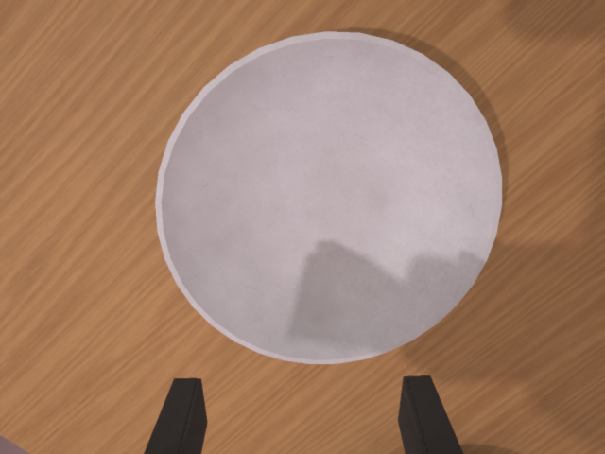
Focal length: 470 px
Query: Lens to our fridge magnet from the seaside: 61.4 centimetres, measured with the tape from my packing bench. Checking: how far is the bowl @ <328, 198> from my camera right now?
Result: About 28.3 centimetres.
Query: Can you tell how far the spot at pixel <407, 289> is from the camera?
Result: Its depth is about 28.8 centimetres.
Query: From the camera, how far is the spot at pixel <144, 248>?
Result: Estimated at 29 centimetres.
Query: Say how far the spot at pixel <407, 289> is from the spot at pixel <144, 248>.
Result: The distance is about 16.3 centimetres.
